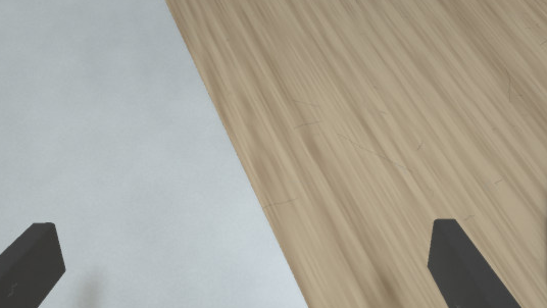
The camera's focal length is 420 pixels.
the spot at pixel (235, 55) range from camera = 19 centimeters
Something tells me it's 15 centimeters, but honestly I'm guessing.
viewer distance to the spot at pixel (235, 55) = 19 centimeters
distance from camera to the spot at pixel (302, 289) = 15 centimeters
